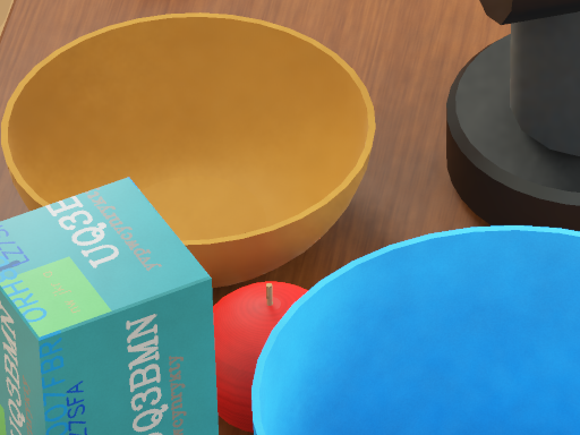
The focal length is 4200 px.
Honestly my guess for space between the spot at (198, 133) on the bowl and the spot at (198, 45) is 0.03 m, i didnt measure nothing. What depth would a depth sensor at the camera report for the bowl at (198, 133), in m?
Measured from the camera, the bowl at (198, 133) is 1.88 m away.
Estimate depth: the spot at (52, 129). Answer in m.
Seen from the camera, the spot at (52, 129) lies at a depth of 1.85 m.
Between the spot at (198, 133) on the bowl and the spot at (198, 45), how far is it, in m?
The Euclidean distance from the spot at (198, 133) on the bowl to the spot at (198, 45) measures 0.04 m.
